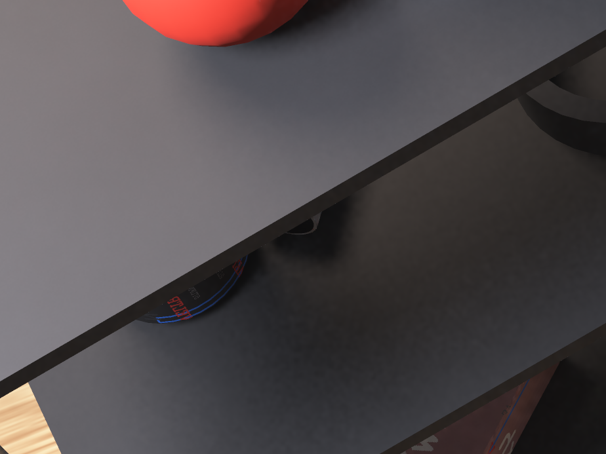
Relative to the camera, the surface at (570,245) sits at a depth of 82.2 cm.
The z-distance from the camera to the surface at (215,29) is 67.1 cm.
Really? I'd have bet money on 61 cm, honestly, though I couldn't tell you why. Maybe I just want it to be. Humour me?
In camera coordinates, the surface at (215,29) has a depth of 67.1 cm.
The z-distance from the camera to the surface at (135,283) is 67.1 cm.
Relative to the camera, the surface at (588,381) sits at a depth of 97.2 cm.
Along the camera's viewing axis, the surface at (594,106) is 81.9 cm out.
